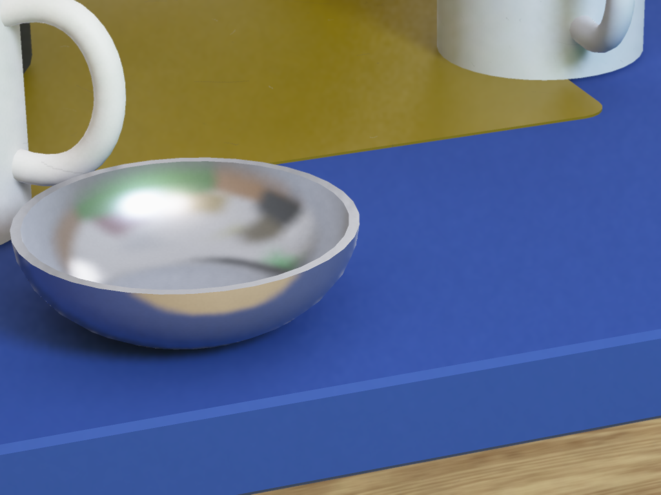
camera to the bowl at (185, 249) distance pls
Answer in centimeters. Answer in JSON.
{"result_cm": 74.5}

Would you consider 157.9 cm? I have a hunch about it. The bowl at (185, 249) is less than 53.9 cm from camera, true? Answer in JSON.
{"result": false}

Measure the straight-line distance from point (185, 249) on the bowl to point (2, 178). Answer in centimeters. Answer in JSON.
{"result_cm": 6.3}

